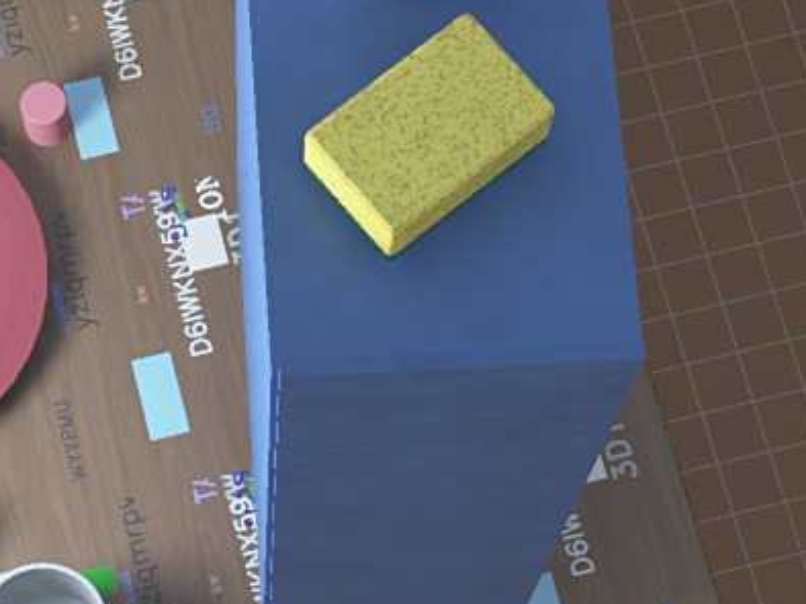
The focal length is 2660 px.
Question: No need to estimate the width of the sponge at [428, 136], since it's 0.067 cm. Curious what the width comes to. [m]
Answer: 0.067 cm can't be right. It looks like about 0.067 m.

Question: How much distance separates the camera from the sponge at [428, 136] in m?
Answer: 1.17 m.

